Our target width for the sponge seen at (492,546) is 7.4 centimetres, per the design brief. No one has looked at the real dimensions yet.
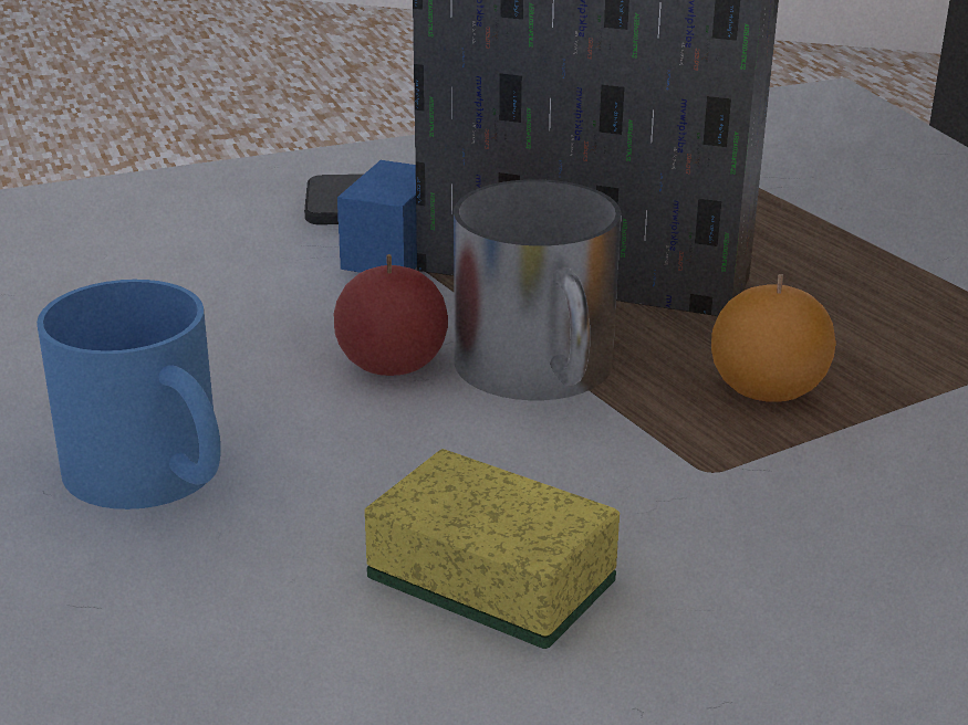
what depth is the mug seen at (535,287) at Approximately 82.3 centimetres
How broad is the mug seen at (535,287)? Approximately 8.7 centimetres
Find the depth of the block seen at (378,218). Approximately 97.2 centimetres
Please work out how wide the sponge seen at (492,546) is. Approximately 7 centimetres
